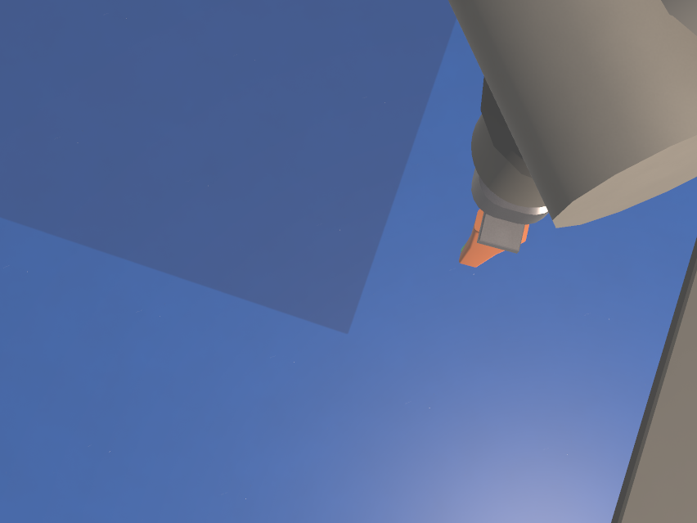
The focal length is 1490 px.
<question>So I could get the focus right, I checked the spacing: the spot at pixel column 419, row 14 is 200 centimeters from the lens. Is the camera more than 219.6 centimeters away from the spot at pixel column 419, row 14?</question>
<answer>Nope.</answer>
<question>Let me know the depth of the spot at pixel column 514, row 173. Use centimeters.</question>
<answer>84.1 centimeters.</answer>
